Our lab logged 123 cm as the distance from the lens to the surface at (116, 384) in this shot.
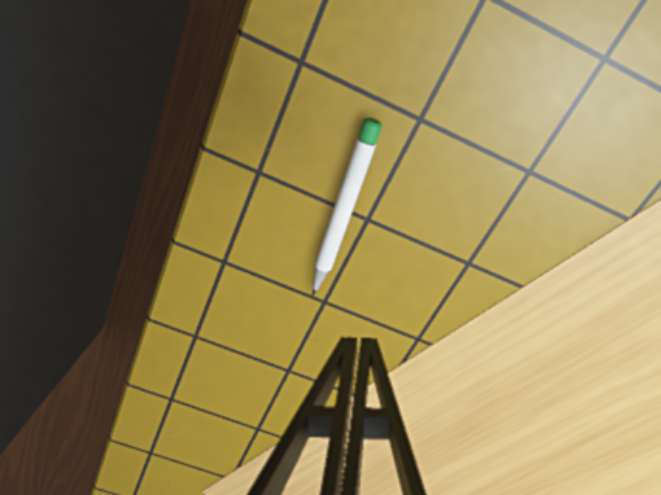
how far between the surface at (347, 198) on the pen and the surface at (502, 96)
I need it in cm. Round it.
7

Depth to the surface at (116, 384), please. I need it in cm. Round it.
123

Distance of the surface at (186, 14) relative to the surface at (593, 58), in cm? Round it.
74

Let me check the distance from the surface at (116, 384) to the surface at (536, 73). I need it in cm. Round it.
125

